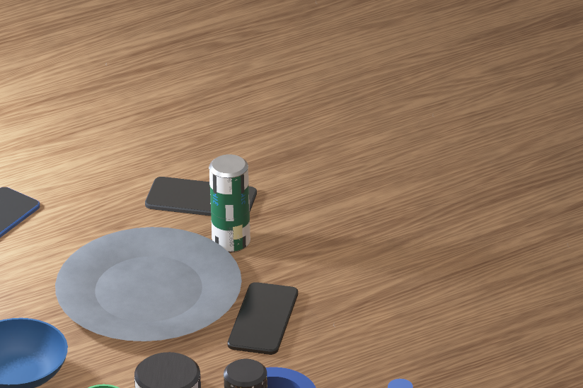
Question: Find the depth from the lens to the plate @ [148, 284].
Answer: 3.47 meters

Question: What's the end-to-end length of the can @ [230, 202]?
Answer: 0.14 meters

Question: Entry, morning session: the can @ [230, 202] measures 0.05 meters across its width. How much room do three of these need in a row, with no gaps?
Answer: 0.15 meters

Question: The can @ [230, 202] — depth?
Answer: 3.39 meters

